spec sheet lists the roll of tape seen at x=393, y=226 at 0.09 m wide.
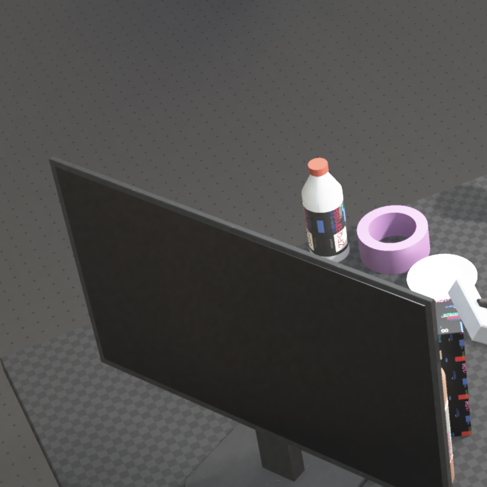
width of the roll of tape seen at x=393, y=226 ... 0.09 m
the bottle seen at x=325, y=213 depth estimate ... 2.29 m
